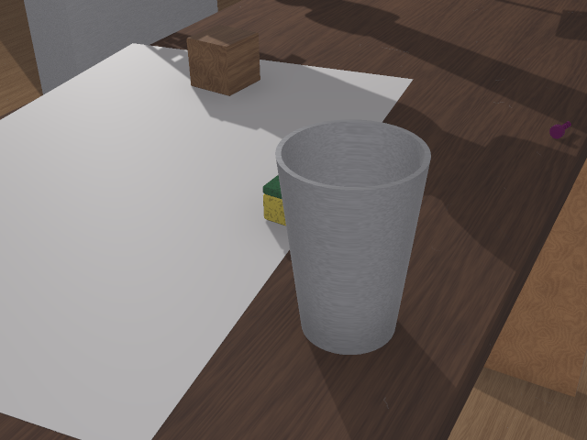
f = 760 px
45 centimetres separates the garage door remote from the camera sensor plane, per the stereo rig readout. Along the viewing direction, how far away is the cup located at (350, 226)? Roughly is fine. It's roughly 37 centimetres from the lens.
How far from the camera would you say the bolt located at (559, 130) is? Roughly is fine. It's about 65 centimetres away.
